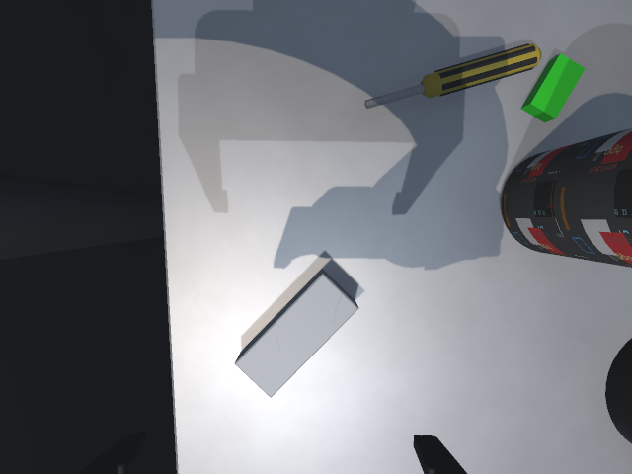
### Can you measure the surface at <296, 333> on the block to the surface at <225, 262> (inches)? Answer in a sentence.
The distance is about 2.7 inches.

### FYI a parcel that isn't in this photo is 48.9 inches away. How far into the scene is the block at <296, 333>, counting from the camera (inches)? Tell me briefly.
Estimated at 9.8 inches.

